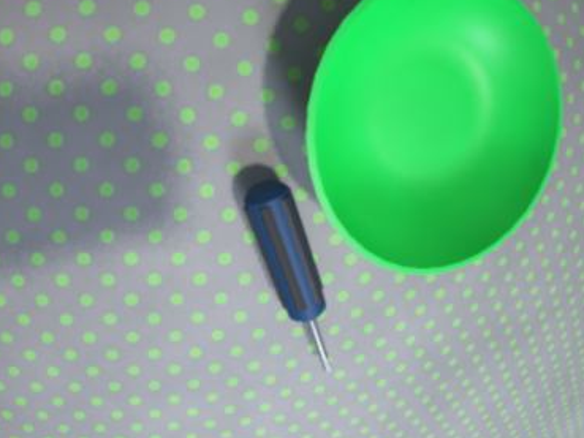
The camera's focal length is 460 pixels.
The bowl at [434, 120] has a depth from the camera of 21.1cm.
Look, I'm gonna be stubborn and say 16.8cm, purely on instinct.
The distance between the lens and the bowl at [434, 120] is 21.1cm.
